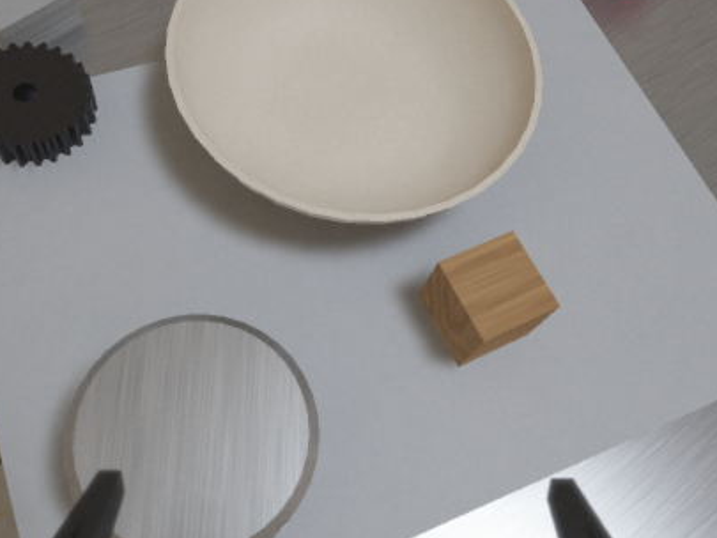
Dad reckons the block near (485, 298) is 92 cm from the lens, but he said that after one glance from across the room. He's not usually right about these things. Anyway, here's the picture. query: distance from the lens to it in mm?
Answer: Approximately 278 mm.
